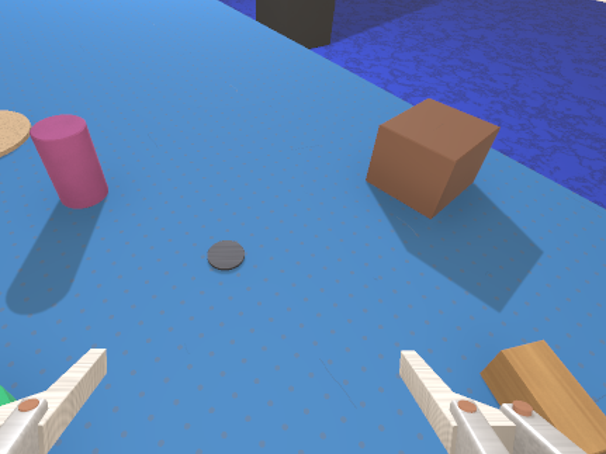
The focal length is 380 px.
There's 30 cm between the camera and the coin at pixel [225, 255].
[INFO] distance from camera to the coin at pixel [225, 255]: 30 cm.
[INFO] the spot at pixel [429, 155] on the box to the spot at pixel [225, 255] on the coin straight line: 18.8 cm.
